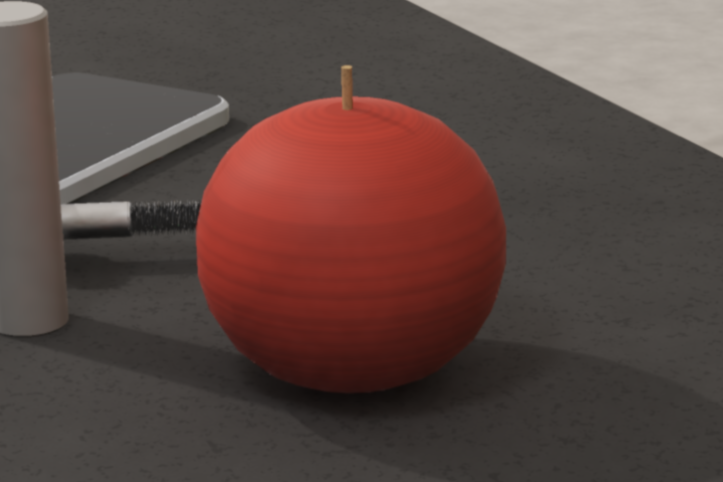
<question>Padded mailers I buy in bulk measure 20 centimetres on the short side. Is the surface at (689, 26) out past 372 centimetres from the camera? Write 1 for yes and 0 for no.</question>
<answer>0</answer>
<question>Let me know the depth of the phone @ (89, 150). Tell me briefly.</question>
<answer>The distance from the camera to the phone @ (89, 150) is 75 centimetres.</answer>
